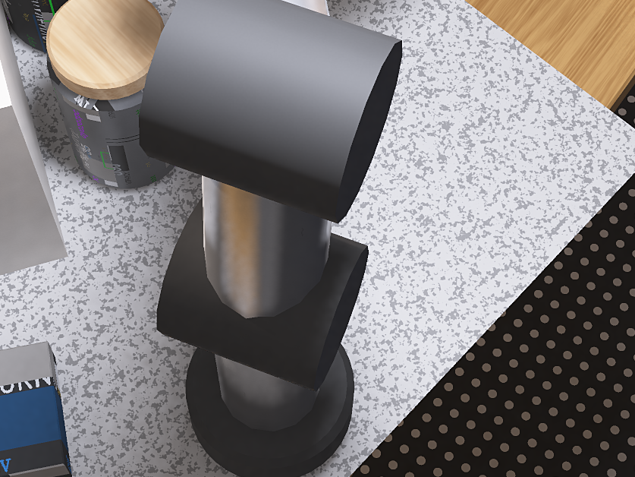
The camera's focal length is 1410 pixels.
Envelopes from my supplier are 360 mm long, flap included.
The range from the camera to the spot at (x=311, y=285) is 572 mm.
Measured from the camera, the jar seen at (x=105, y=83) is 705 mm away.
